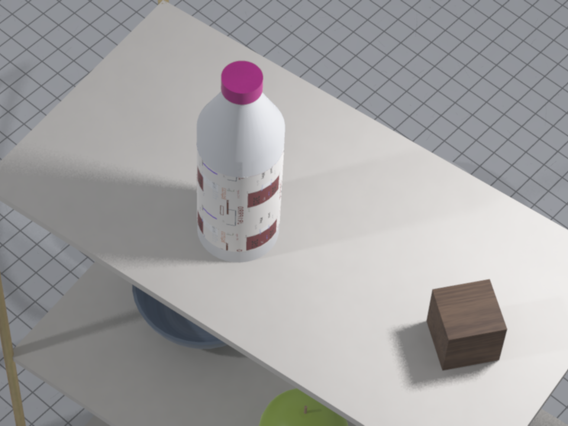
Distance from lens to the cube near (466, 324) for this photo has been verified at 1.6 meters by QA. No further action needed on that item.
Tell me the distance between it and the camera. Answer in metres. 1.6 meters
